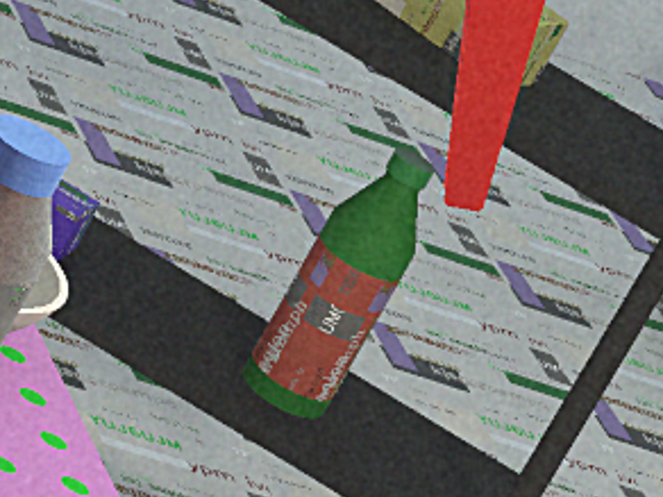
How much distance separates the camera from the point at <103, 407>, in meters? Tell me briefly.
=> It's 3.8 m away.
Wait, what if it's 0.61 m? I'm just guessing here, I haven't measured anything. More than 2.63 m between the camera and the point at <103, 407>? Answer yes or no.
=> yes
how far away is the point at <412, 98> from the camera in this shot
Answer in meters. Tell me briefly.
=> About 4.84 m.
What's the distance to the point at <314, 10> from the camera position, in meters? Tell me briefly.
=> 3.09 m, roughly.
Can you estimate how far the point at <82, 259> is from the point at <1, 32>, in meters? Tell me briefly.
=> My estimate is 1.18 m.
